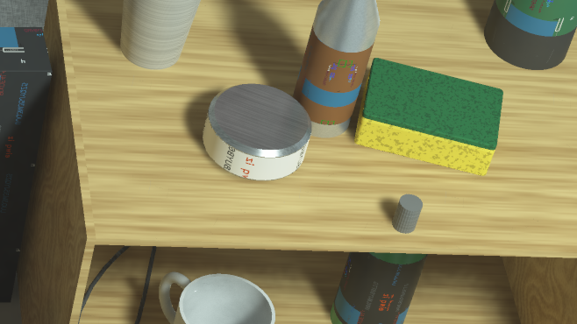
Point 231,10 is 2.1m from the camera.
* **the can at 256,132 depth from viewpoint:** 1.94m
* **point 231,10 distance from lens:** 2.1m
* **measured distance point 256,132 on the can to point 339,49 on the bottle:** 0.1m
